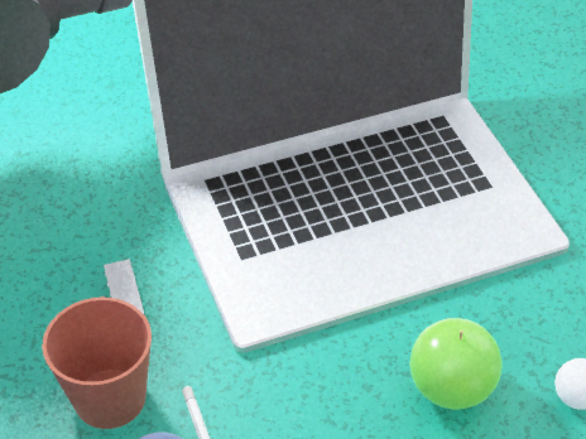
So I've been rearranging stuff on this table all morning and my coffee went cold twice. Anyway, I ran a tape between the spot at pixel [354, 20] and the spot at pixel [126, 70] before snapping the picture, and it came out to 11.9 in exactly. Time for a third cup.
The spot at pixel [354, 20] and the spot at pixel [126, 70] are 11.9 in apart.
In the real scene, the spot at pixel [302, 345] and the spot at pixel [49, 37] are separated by 14.7 in, point to point.
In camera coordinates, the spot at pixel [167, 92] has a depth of 44.3 in.
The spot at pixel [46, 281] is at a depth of 43.7 in.
